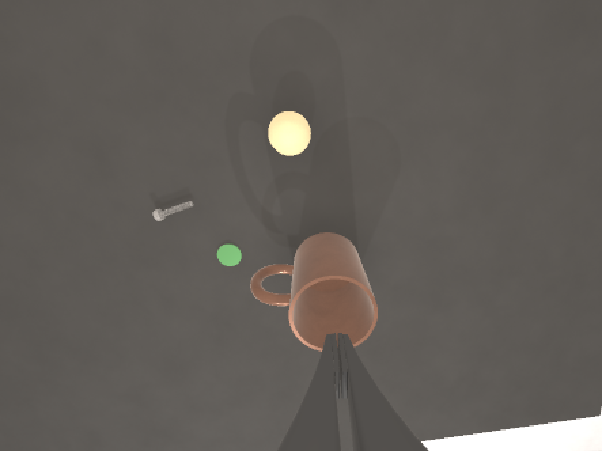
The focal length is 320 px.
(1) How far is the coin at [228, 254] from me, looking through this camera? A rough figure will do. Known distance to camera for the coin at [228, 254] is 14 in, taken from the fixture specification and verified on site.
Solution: Based on your figure, 14 in.
